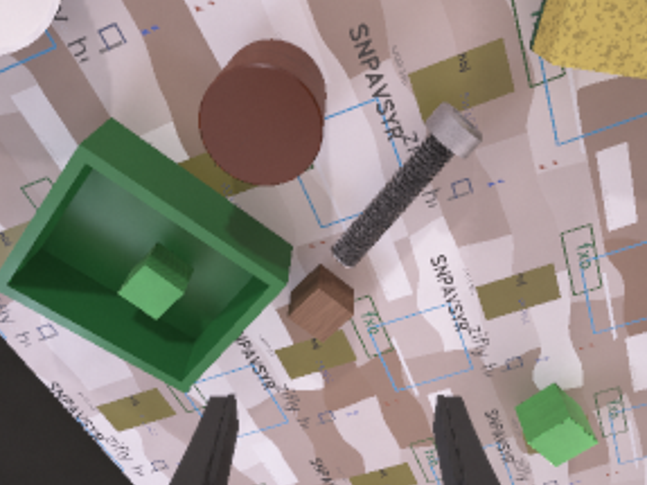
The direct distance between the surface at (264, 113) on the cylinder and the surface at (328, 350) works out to 8 inches.
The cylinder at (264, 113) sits 10 inches from the camera.
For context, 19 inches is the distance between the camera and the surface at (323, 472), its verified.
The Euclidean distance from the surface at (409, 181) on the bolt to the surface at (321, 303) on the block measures 4 inches.
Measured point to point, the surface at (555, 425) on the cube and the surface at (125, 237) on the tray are 13 inches apart.
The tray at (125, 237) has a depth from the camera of 15 inches.
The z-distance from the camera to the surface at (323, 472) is 19 inches.
